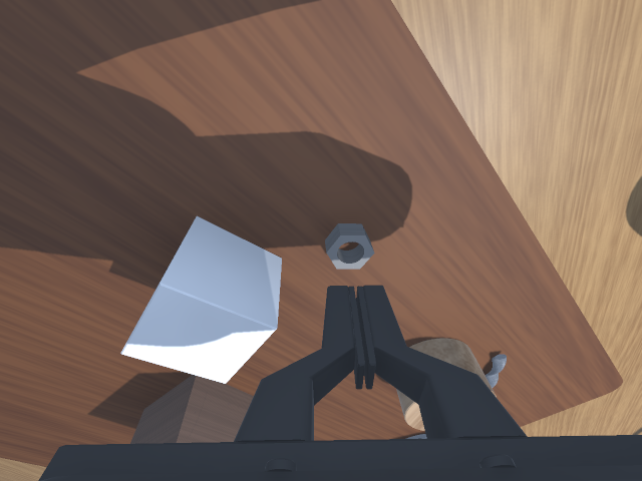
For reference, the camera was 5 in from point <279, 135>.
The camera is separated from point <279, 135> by 5 in.
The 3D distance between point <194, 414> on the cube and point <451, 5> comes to 10.1 in.
